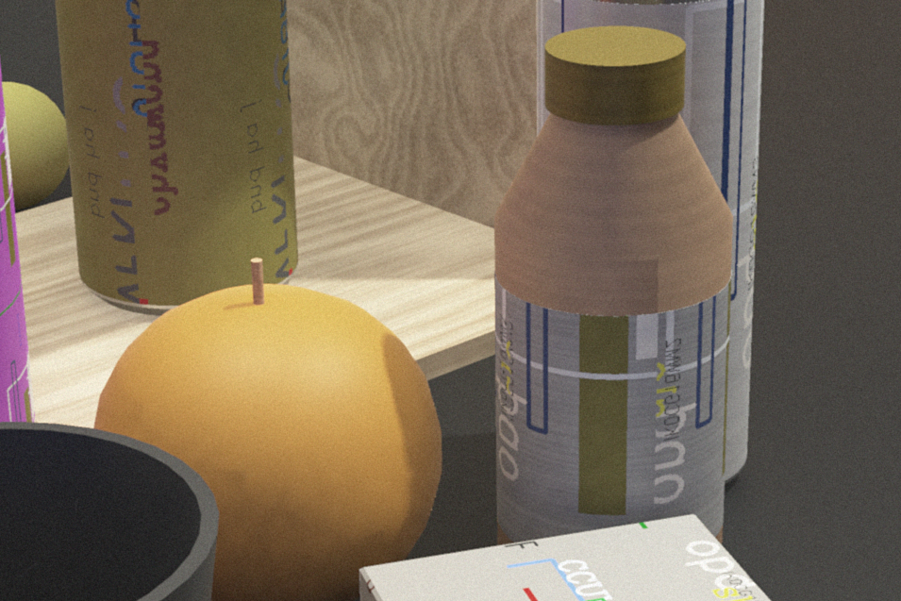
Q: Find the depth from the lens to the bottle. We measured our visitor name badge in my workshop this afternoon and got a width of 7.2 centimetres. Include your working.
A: Real size ≈ 5.1 cm
Edges: (494, 285), (730, 285)
Apparent size = 730 - 494 = 236 px
Focal length ≈ 2370 px
Depth = focal length * real size / apparent size = 2370 * 5.1 / 236 = 51.2 cm
